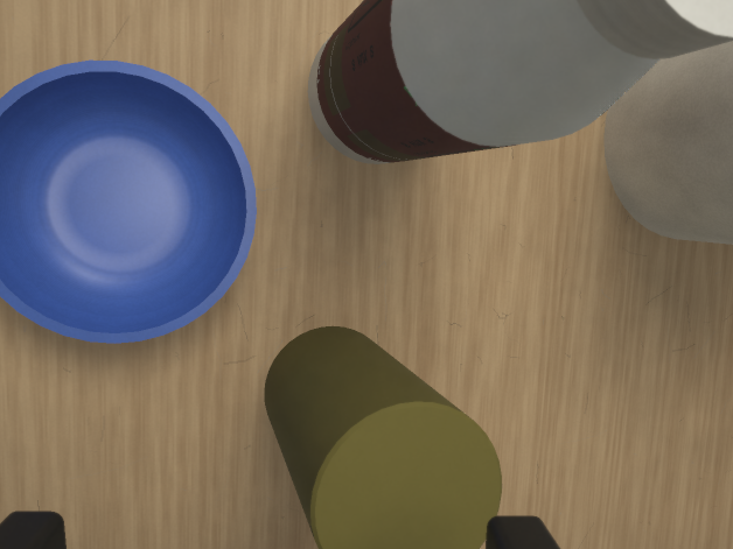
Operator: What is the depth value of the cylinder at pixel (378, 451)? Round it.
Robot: 0.14 meters
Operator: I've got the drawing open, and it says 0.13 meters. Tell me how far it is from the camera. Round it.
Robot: 0.13 meters
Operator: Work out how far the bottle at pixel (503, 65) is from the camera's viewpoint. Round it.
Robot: 0.1 meters
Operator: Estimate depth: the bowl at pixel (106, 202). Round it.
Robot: 0.18 meters
